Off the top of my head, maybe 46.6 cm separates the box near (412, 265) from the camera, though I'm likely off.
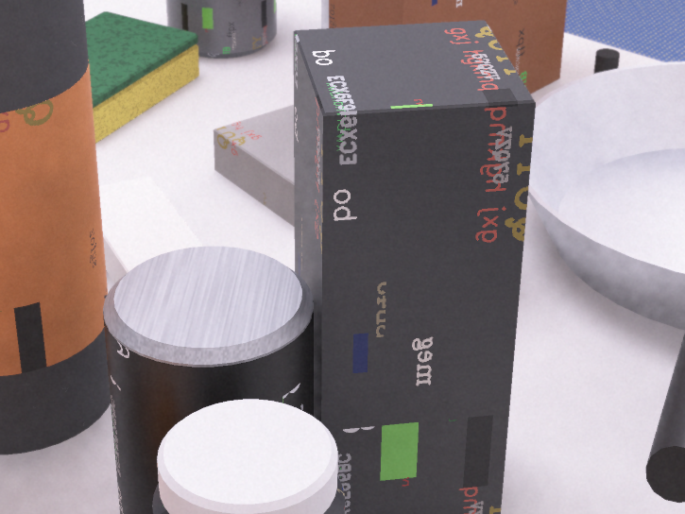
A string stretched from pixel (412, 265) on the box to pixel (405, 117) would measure 5.7 cm.
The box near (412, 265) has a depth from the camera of 53.6 cm.
